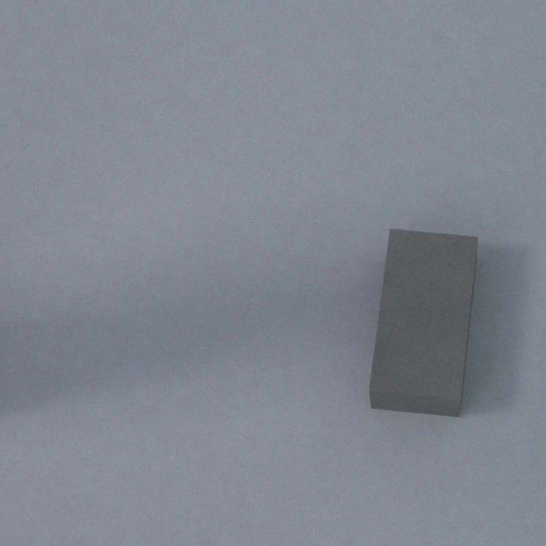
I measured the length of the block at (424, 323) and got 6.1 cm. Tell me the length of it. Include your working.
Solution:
True size = 6.1 cm (your figure)
No estimate is needed, so the answer is 6.1 cm.
